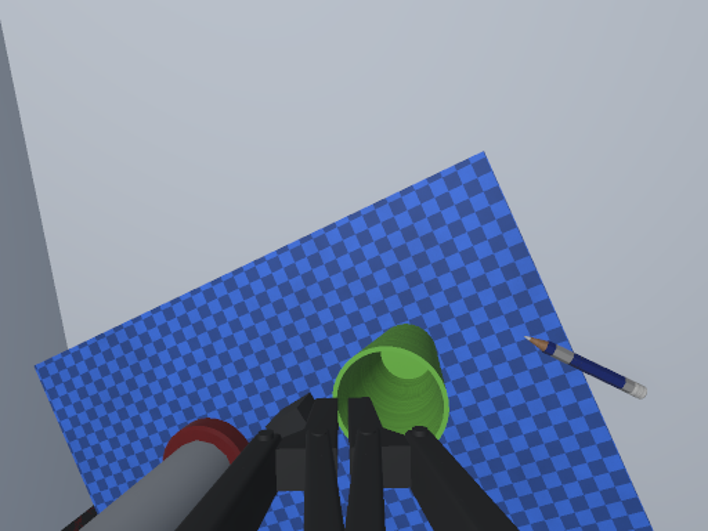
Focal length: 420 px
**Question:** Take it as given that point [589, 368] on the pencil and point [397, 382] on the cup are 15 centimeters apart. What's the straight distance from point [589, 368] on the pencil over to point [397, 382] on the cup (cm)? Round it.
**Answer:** 15 centimeters

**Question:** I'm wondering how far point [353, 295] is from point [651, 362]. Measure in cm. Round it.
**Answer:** 24 centimeters

